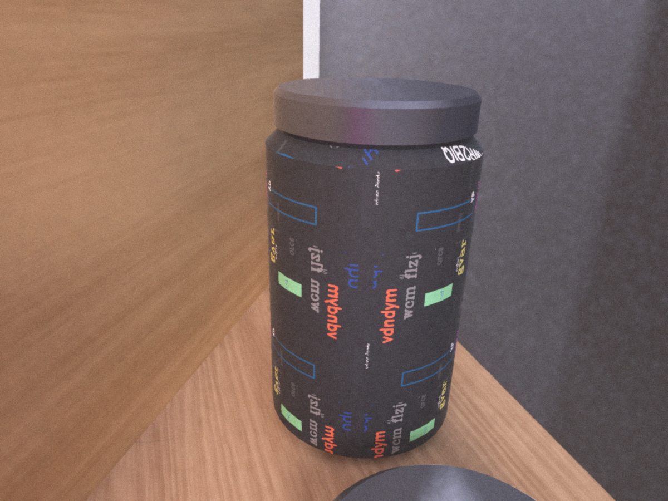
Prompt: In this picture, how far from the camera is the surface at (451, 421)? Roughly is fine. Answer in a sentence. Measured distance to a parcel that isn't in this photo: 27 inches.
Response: Seen from the camera, the surface at (451, 421) lies at a depth of 9 inches.

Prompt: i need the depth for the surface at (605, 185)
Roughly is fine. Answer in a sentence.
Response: The camera depth at the surface at (605, 185) is 12 inches.

